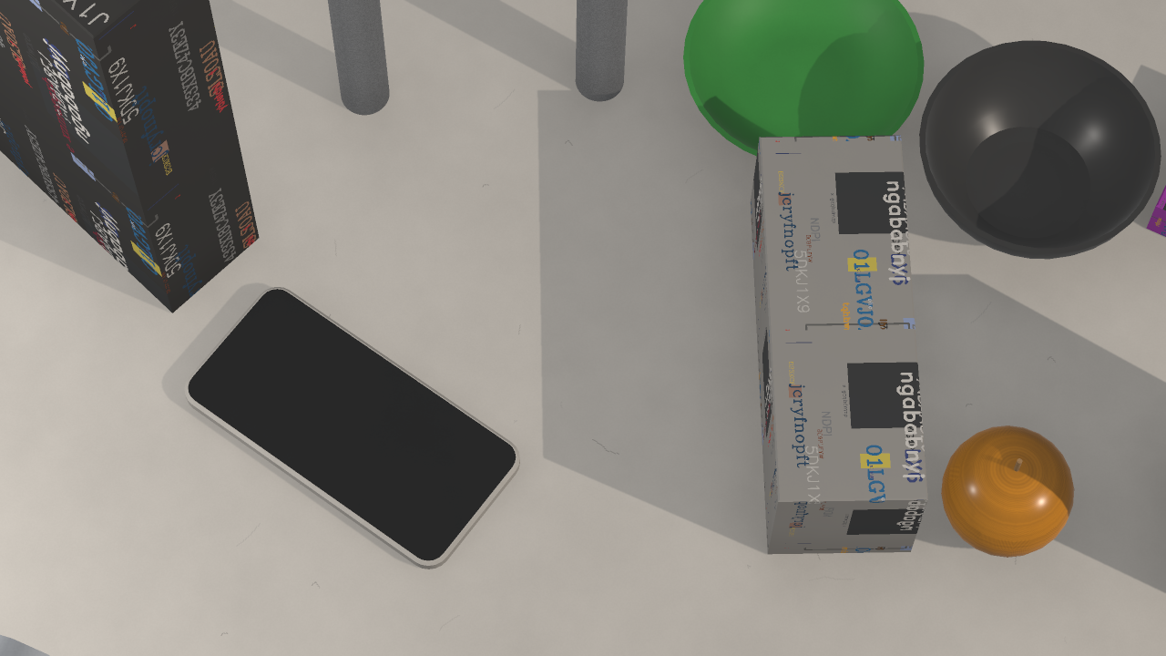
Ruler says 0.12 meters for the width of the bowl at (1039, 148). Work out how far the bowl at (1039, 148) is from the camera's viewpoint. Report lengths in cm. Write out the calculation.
True span = 12.0 cm (your figure)
Edges: (956, 66), (1121, 231)
Apparent span = √((1121 − 956)² + (231 − 66)²) = 233 px
Focal length ≈ 2850 px
Depth = focal length × true span / apparent span = 2850 × 12.0 / 233 = 146.8 cm
